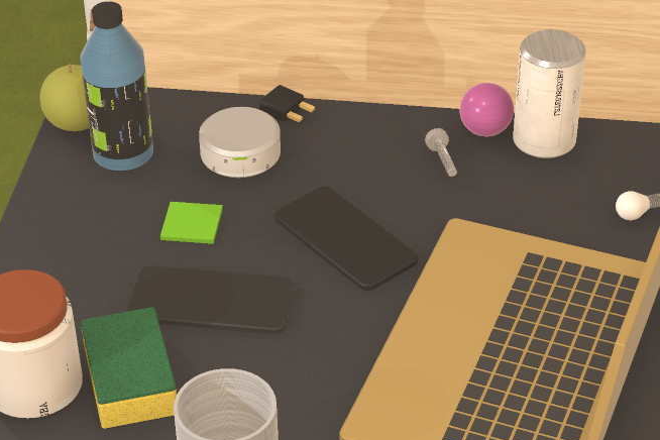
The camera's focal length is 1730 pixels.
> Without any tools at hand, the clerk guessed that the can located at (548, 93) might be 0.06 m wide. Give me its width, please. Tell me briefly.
Around 0.07 m, I'd say.
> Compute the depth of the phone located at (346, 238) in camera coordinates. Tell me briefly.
Depth: 1.72 m.
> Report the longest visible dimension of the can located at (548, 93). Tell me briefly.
Approximately 0.13 m.
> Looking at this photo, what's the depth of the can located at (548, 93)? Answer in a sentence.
I'd say 1.75 m.
